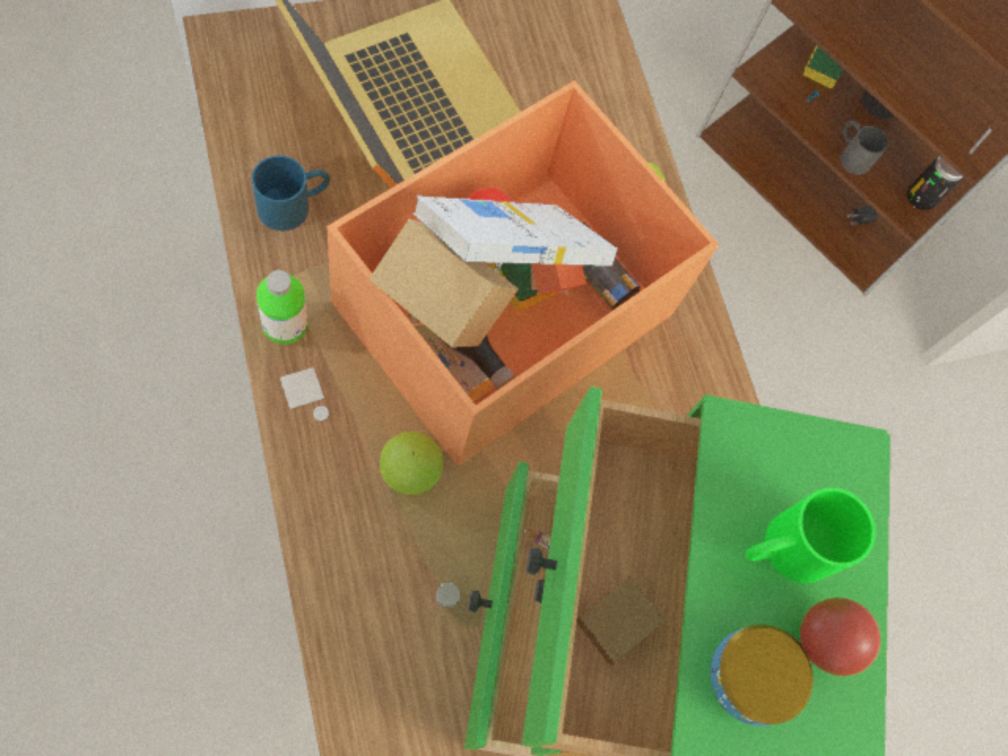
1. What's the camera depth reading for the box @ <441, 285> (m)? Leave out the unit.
1.243
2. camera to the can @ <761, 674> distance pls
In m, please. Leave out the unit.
0.916
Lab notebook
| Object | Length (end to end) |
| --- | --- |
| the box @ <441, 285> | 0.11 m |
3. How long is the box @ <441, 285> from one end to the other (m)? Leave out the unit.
0.11
